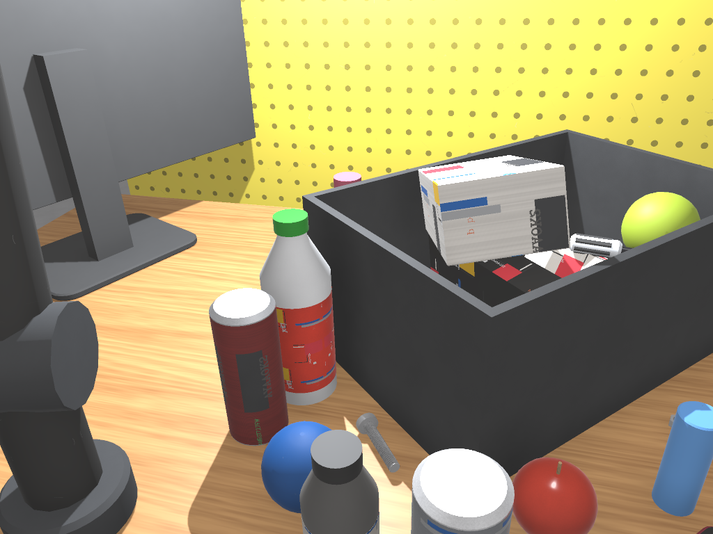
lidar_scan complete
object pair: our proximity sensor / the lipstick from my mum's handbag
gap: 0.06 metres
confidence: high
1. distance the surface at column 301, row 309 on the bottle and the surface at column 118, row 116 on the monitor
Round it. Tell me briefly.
About 0.47 metres.
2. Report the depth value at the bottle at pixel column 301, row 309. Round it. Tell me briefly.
0.51 metres from the camera.
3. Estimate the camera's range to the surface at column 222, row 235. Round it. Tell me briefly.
Roughly 0.9 metres.
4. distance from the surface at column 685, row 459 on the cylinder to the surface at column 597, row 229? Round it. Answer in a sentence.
That's roughly 0.38 metres.
